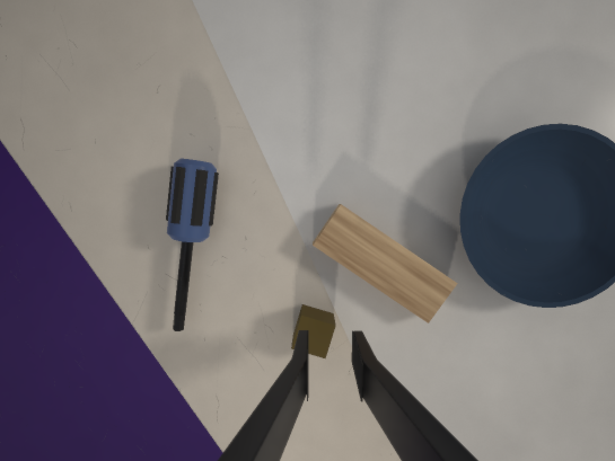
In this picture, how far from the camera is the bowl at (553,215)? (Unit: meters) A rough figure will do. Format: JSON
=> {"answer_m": 0.21}
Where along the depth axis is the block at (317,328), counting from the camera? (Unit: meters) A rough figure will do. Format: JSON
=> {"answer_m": 0.2}
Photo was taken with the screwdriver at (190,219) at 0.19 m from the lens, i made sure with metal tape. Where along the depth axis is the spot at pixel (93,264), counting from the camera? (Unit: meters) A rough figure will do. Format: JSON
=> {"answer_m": 0.22}
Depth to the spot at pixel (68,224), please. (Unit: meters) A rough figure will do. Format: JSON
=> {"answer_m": 0.22}
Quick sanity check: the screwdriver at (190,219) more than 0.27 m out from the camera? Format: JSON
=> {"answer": false}
